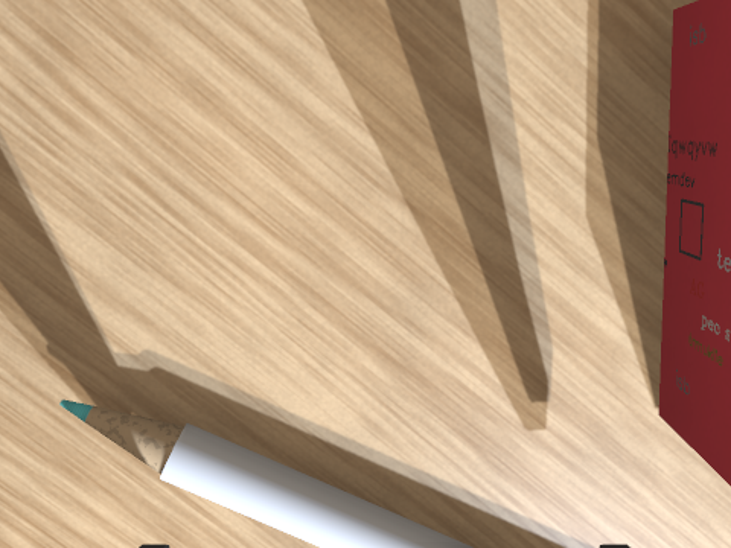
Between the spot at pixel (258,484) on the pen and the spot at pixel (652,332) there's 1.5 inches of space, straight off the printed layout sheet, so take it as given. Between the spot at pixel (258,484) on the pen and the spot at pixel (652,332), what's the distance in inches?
1.5 inches.
